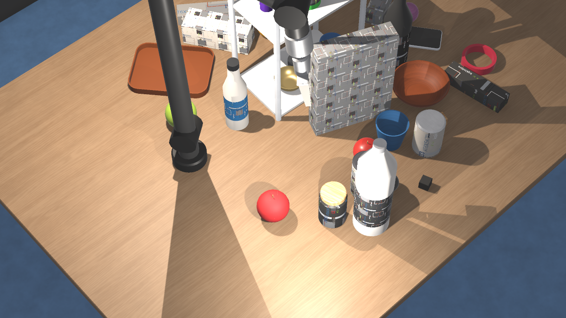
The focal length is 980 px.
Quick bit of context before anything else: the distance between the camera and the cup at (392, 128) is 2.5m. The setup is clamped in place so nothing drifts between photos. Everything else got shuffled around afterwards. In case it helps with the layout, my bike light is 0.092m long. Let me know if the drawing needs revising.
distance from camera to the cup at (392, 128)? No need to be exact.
The camera is 2.5m from the cup at (392, 128).
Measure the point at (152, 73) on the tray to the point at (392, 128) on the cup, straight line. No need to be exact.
Straight line: 0.7m.
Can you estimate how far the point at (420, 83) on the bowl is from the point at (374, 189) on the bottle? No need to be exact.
Straight line: 0.5m.
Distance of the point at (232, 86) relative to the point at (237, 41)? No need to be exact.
Straight line: 0.3m.
